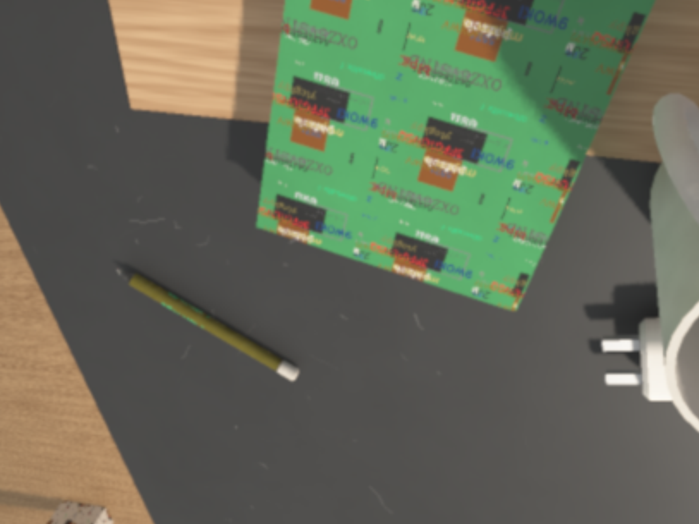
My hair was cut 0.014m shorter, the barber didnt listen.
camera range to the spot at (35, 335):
1.477m
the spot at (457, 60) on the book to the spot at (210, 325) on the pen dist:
0.227m
